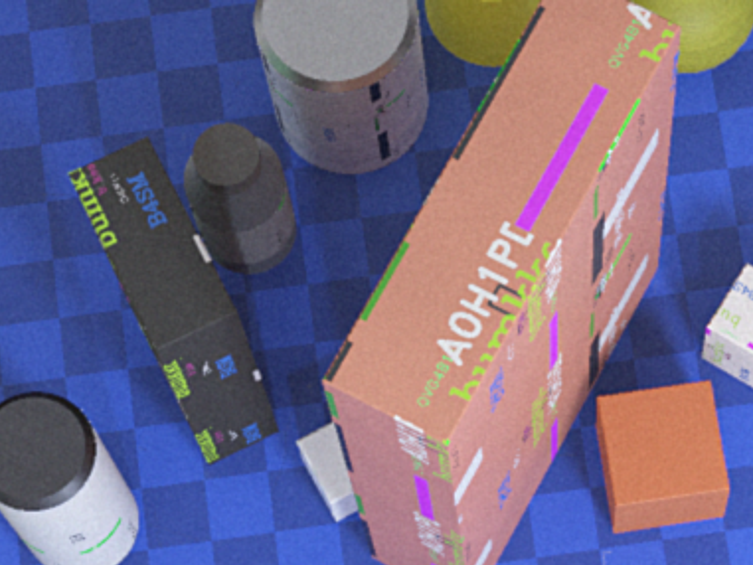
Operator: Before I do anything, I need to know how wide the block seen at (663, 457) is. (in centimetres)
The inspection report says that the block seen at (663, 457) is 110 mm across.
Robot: 11 centimeters
